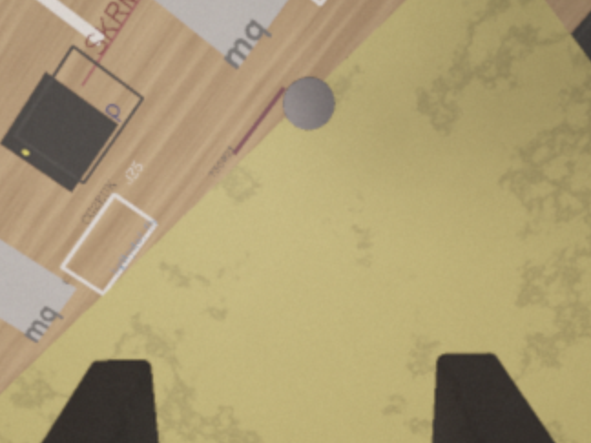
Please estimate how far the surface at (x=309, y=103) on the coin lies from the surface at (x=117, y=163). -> 0.095 m
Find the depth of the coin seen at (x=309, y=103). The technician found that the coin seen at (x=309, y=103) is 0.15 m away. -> 0.15 m
